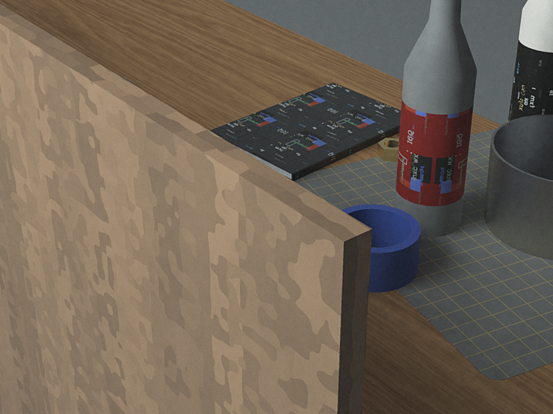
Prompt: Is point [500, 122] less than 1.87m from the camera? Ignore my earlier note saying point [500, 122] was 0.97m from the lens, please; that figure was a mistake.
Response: No.

